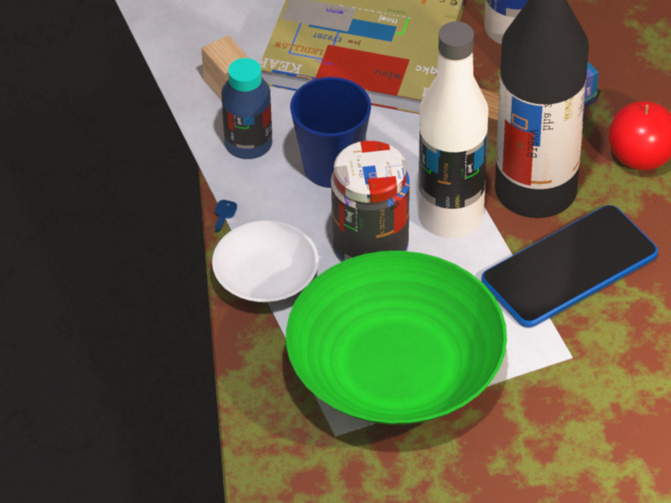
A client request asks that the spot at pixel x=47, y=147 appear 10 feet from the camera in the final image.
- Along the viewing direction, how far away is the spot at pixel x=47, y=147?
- 12 feet.
